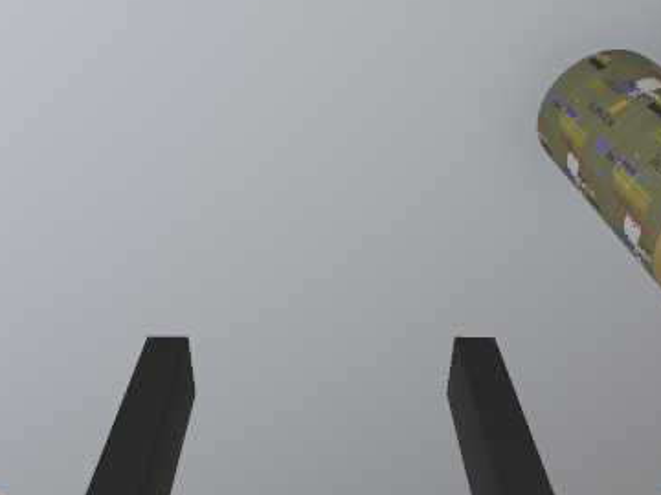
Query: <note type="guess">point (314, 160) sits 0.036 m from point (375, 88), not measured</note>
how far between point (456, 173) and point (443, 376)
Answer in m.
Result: About 0.167 m.
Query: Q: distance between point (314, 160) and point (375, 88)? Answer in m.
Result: About 0.049 m.
